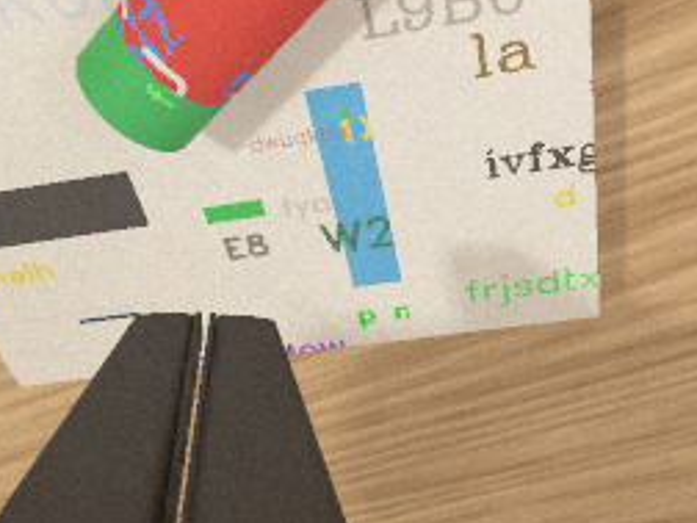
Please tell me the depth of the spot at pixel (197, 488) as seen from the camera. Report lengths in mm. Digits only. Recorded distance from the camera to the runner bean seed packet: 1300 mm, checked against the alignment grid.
78
